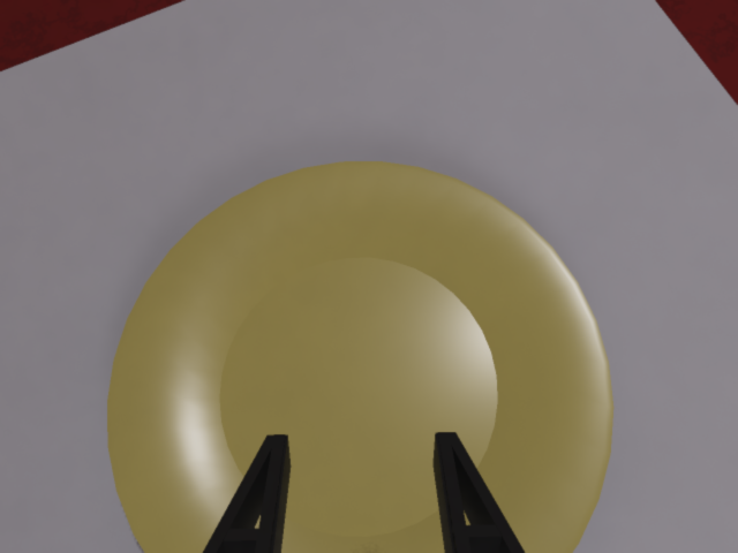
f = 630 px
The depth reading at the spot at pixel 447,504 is 13.6 cm.
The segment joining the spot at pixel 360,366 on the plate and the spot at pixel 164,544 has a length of 11 cm.
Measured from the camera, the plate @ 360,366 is 29 cm away.
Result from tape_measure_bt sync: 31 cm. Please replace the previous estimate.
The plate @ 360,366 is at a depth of 31 cm.
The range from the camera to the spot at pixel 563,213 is 33.6 cm.
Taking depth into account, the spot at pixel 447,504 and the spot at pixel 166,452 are 18.8 cm apart.
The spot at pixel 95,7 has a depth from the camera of 163.9 cm.
